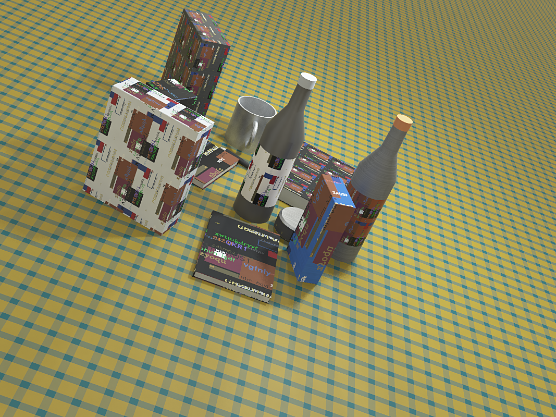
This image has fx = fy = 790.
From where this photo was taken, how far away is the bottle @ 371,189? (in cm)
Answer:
approx. 143.8 cm
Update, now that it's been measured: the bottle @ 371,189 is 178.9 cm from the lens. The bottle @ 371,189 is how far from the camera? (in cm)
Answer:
178.9 cm
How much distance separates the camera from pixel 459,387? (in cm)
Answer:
approx. 166.6 cm
